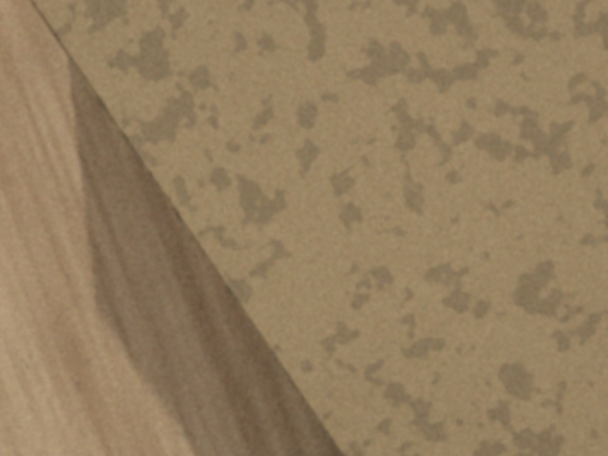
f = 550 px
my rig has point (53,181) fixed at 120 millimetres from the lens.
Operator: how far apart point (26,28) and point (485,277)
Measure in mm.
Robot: 106
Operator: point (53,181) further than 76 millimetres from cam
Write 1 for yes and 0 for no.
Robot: 1
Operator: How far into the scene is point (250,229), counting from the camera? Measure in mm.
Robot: 80
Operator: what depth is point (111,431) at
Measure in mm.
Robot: 117
